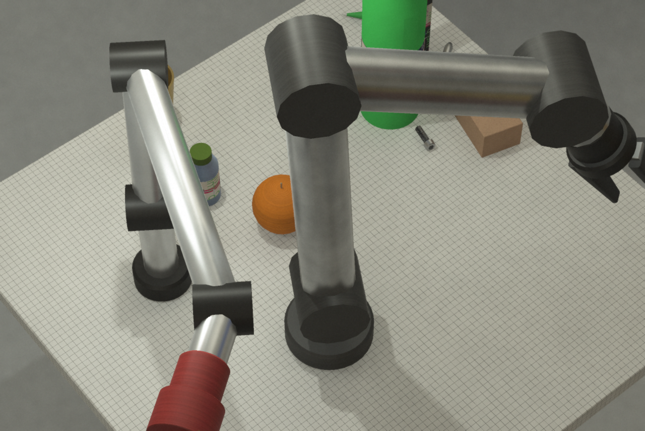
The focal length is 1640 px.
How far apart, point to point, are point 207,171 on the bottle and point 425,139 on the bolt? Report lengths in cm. 33 cm
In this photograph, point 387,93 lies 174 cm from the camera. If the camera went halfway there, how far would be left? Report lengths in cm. 87 cm
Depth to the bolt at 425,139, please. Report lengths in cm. 234 cm
